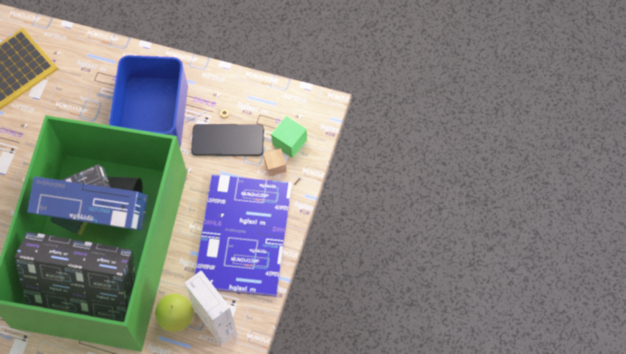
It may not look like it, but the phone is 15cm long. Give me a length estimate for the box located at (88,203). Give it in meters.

Around 0.22 m

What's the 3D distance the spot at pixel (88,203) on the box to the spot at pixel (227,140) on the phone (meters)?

Around 0.38 m

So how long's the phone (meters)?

0.15 m

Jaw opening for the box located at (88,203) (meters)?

Around 0.07 m

